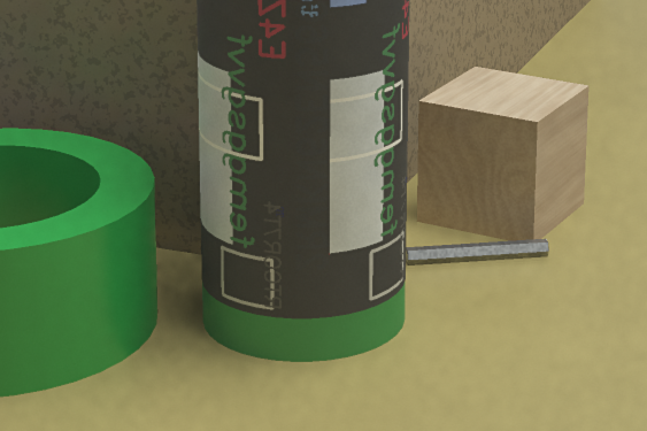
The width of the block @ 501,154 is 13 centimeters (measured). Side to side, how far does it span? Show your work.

Real size = 13.0 cm, as given
No estimate is needed, so the answer is 13.0 cm.
